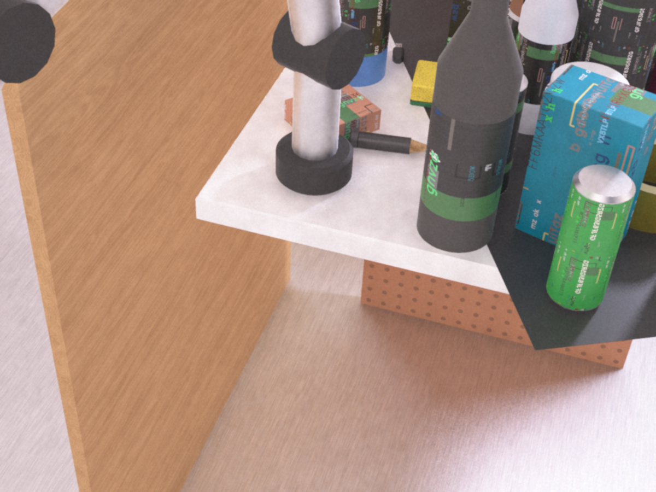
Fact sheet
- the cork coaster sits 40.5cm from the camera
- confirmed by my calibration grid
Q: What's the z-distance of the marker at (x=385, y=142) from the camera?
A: roughly 111.3cm
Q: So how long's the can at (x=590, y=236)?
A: roughly 13.8cm
